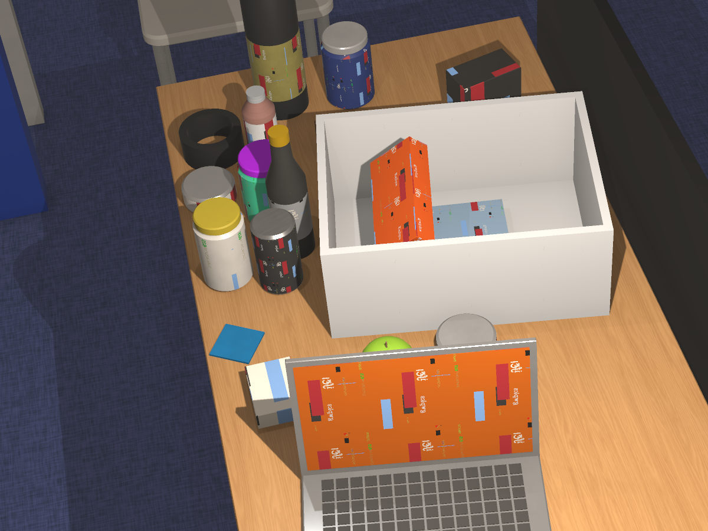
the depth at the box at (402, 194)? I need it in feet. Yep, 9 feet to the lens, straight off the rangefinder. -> 9 feet
